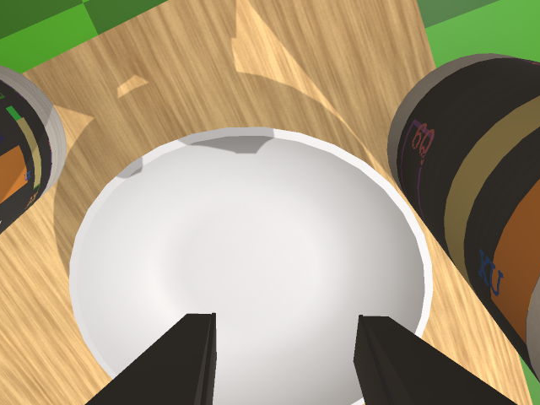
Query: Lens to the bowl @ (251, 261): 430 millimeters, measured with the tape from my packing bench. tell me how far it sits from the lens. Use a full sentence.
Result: Measured from the camera, the bowl @ (251, 261) is 430 millimeters away.
